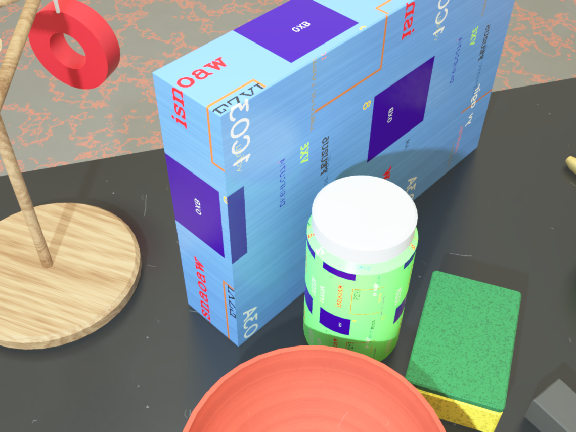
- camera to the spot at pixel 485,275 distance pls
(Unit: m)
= 0.553
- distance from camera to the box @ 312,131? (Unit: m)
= 0.431
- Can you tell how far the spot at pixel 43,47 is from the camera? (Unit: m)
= 0.566
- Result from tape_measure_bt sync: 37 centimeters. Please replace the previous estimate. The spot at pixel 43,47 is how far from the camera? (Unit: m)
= 0.37
